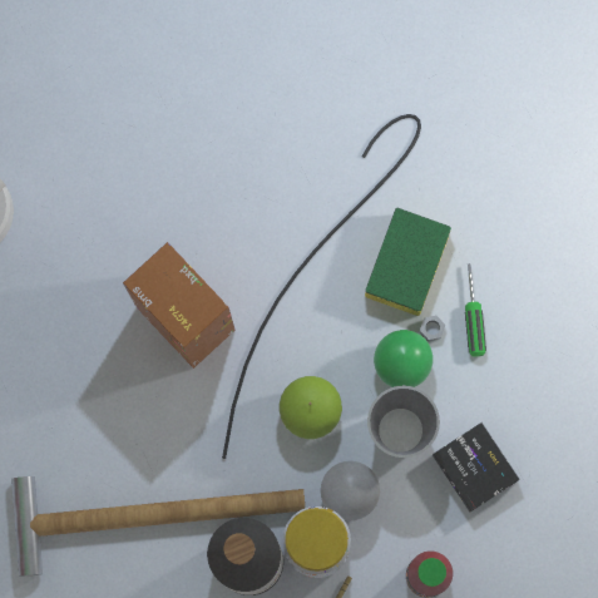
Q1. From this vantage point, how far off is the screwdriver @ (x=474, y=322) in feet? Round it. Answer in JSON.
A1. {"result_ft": 8}

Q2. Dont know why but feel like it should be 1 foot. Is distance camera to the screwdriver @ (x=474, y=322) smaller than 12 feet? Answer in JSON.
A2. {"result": true}

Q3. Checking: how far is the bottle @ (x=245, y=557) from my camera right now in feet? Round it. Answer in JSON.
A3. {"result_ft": 7}

